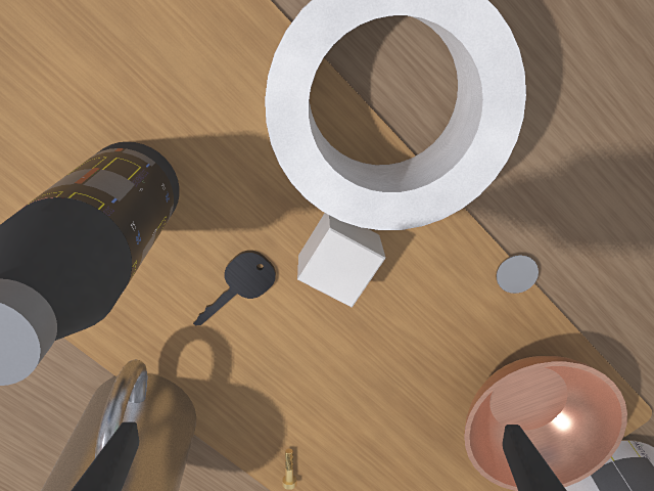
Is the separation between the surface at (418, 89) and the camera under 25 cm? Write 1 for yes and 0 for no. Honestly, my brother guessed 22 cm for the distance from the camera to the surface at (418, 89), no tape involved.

0

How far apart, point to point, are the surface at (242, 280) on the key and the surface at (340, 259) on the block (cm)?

7

